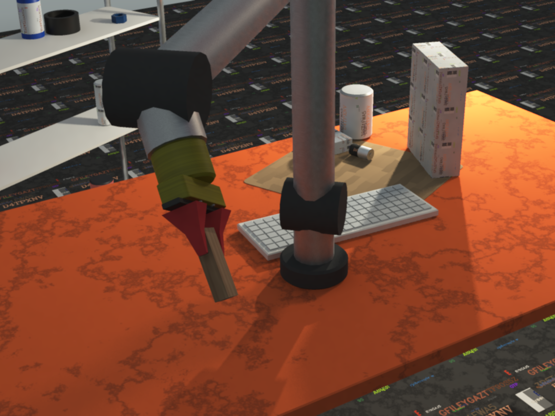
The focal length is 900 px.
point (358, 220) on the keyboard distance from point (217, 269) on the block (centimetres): 76.6
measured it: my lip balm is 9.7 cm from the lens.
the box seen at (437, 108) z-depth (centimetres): 178.4
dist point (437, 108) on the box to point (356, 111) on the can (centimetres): 26
